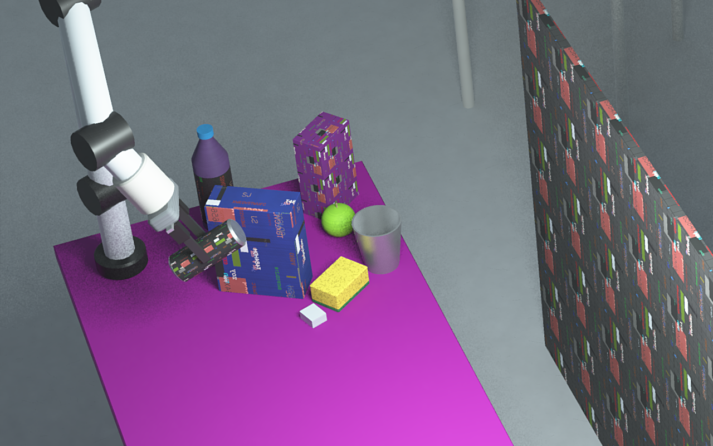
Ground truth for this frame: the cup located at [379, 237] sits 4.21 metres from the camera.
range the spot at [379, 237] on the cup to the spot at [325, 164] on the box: 0.18 metres
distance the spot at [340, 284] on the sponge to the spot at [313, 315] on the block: 0.07 metres
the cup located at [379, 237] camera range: 4.21 metres
